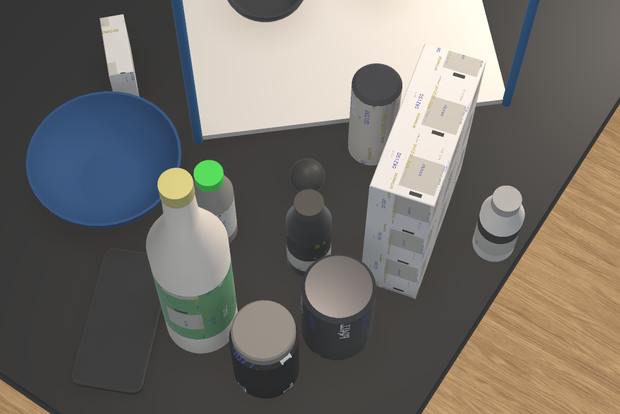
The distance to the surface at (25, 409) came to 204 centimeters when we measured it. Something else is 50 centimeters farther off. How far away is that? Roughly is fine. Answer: 254 centimeters
